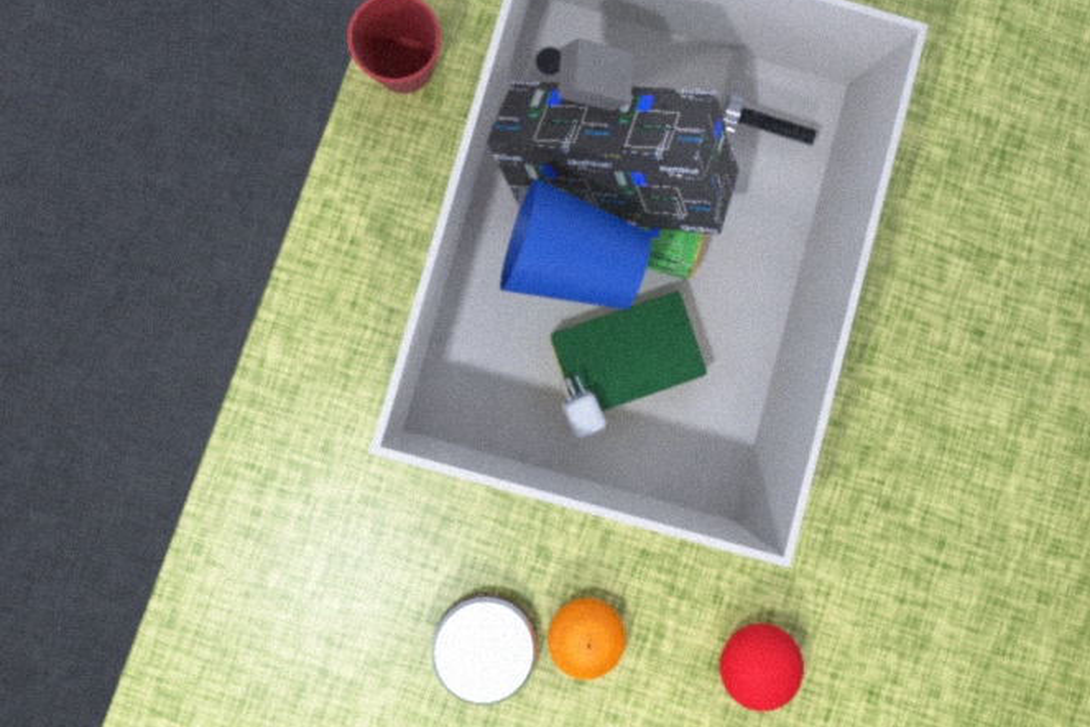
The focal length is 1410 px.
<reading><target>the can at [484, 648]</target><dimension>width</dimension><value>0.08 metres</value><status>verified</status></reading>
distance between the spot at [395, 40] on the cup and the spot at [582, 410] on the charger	0.34 metres
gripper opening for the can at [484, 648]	0.08 metres
